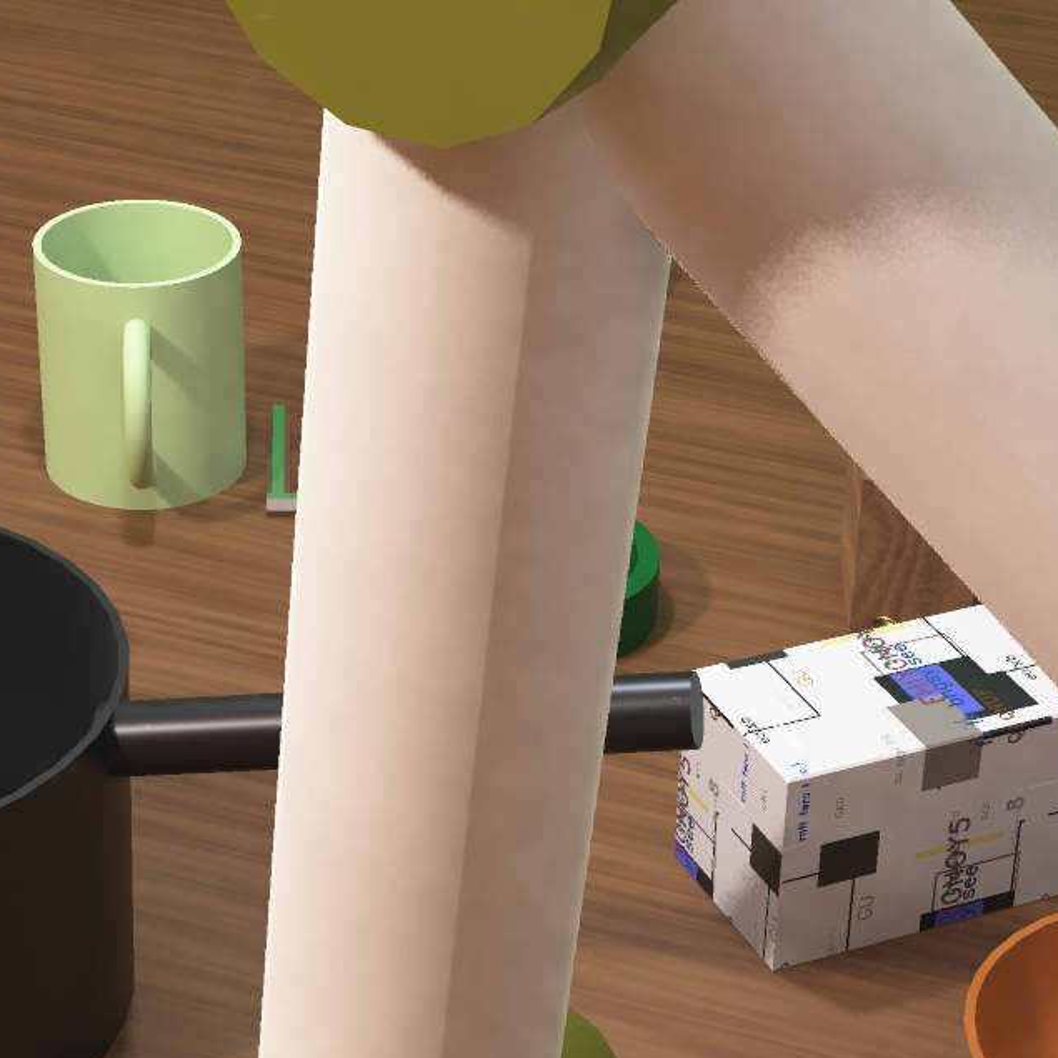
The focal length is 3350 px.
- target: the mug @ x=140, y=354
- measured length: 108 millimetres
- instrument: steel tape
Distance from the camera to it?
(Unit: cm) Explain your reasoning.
Actual size = 10.8 cm (as stated)
Opposite edges: (135, 200), (145, 508)
Size in the image = √((145 − 135)² + (508 − 200)²) = 308 px
Distance from the camera = focal length × actual size ÷ size in the image = 3350 × 10.8 ÷ 308 = 117.5 cm
